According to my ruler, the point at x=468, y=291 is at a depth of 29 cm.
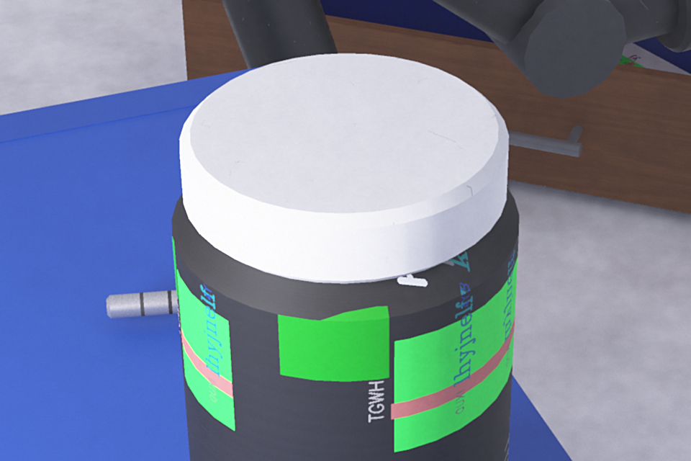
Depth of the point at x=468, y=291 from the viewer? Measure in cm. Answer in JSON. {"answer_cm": 29}
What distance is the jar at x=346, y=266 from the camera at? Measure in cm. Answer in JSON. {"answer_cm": 28}
